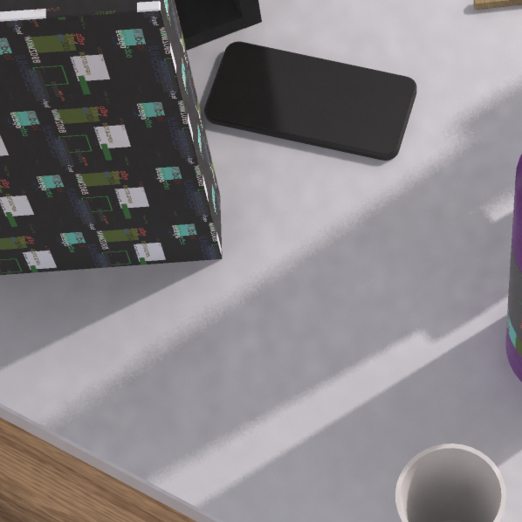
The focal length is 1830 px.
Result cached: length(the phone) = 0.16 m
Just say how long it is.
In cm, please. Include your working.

Real span = 16.0 cm (your figure)
Answer: 16.0 cm
